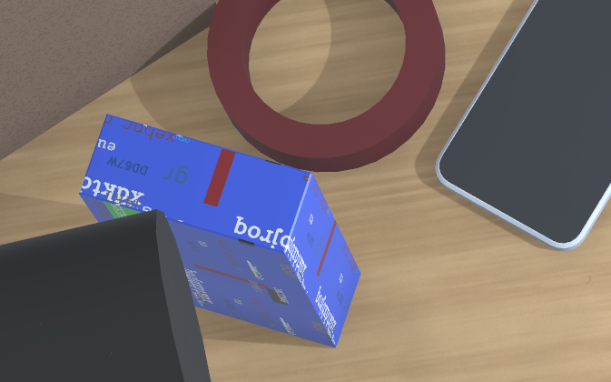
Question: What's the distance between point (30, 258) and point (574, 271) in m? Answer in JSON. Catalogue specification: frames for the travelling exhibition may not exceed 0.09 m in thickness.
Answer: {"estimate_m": 0.35}

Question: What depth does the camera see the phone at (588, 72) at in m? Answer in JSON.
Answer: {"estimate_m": 1.98}

